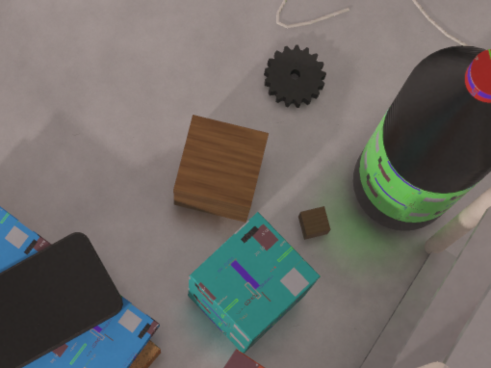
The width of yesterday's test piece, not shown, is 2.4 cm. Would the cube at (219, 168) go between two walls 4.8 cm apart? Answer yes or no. no
